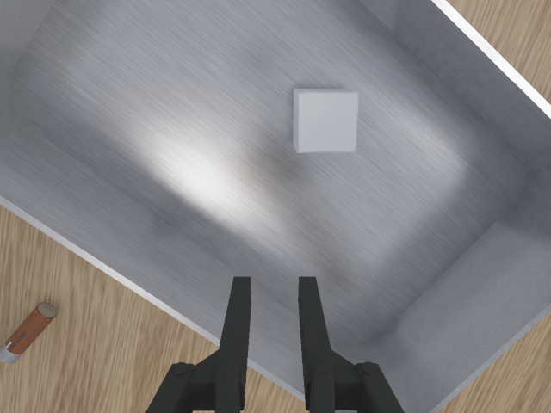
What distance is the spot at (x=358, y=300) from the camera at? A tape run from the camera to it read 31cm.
31cm
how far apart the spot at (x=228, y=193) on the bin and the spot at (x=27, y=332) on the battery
16.9cm
